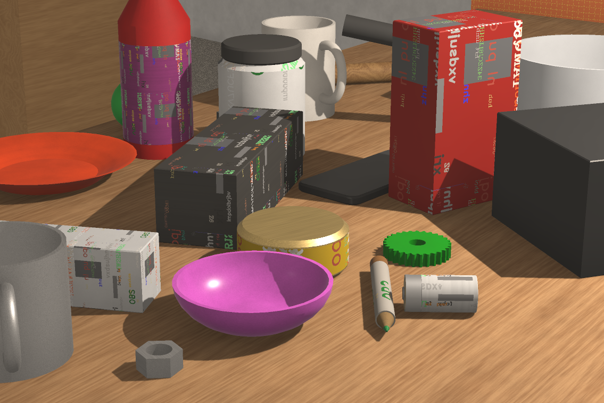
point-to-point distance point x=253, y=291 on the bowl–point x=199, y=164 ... 145 mm
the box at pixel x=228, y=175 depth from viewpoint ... 951 mm
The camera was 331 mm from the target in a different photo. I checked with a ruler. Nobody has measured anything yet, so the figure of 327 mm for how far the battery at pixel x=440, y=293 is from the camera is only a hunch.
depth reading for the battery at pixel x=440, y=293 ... 843 mm
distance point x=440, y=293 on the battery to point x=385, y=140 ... 442 mm
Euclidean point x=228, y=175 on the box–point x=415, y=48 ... 200 mm
